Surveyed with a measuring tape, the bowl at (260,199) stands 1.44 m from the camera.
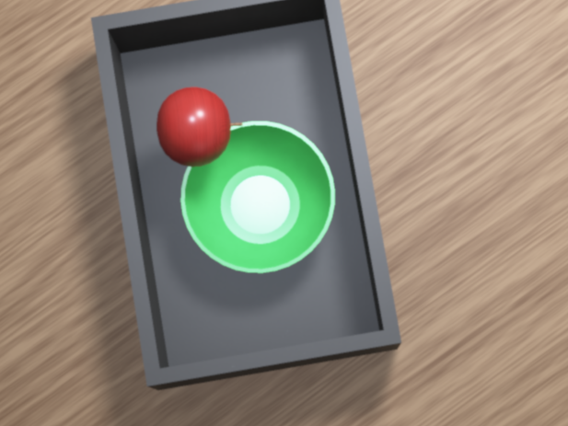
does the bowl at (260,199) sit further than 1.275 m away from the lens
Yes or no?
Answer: Yes
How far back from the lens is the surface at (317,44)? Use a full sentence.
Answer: Relative to the camera, the surface at (317,44) sits at a depth of 1.469 m.
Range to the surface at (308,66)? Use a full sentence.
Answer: The range from the camera to the surface at (308,66) is 1.466 m.
